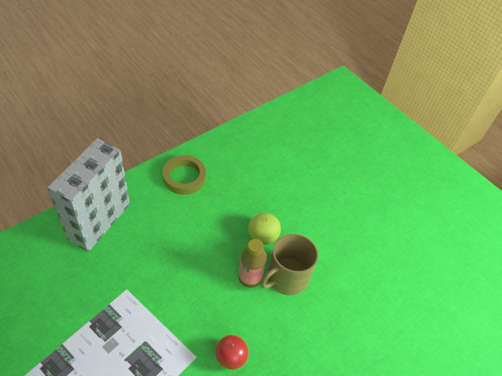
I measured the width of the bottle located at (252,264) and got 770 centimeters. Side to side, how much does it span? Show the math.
770 centimeters can't be right, so I'll go by the picture.
Distance from the camera: about 103.6 cm
Endpoints: (240, 261), (264, 265)
Size in the image = sqrt((264 - 240)^2 + (265 - 261)^2) = 24 px
Focal length: about 520 px
Physical size = distance from the camera * size in the image / focal length = 103.6 * 24 / 520 = 4.8 cm
